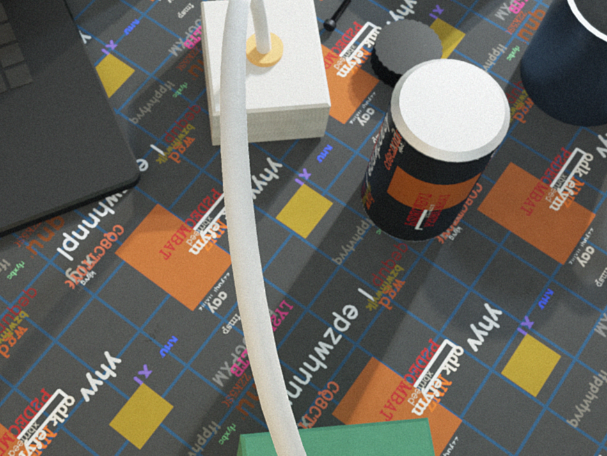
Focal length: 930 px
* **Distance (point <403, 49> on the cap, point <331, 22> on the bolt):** 57 millimetres
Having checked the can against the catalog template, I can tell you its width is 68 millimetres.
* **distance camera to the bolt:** 712 millimetres
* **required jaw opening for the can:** 68 millimetres
